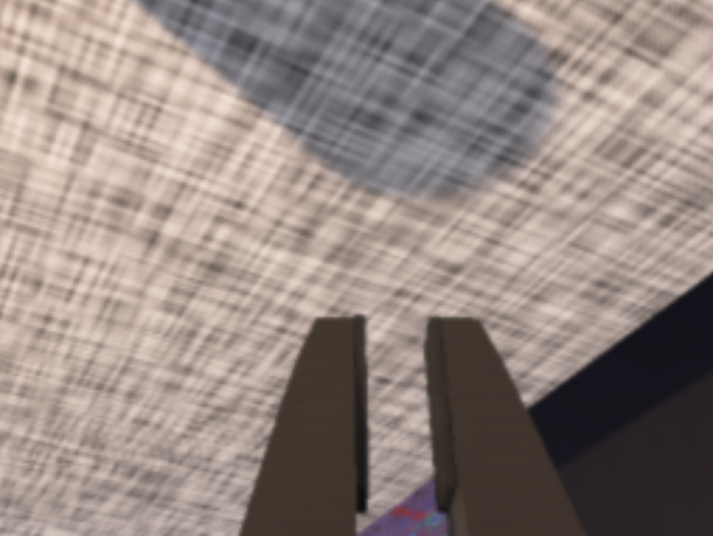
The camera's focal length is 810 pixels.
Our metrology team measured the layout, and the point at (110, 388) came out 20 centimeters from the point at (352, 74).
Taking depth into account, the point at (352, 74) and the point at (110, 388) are 20 centimeters apart.
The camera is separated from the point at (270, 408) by 37.1 centimeters.
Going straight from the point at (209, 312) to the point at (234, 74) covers 11.7 centimeters.
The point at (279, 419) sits 10.4 centimeters from the camera.
